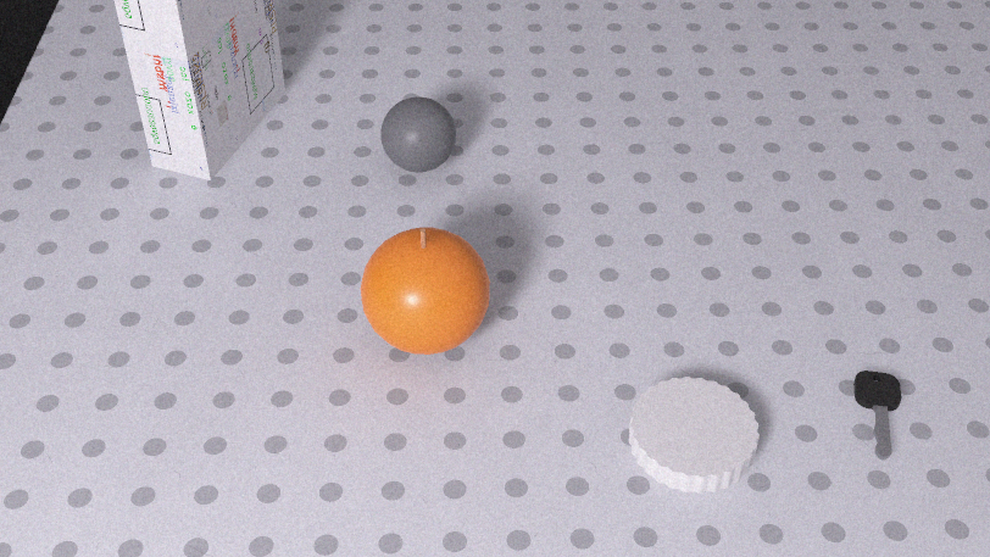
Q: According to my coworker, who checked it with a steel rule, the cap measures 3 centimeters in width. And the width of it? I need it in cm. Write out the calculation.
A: True size ≈ 3.0 cm (given)
So the width is 3.0 cm.
